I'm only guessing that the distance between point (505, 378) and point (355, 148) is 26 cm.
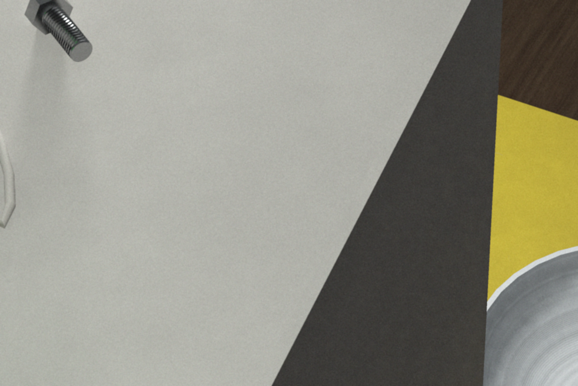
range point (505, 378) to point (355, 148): 49 cm
